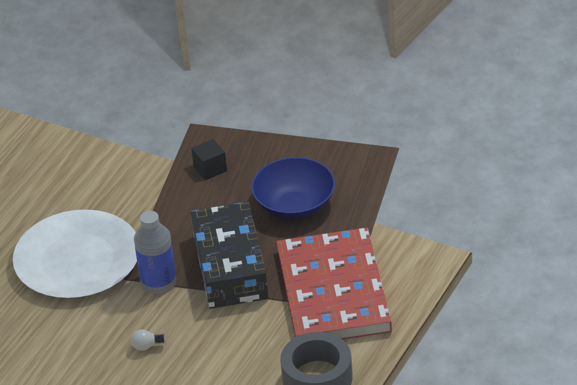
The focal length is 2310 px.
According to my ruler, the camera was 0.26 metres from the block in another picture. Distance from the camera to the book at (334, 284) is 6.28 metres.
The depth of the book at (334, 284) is 6.28 metres.
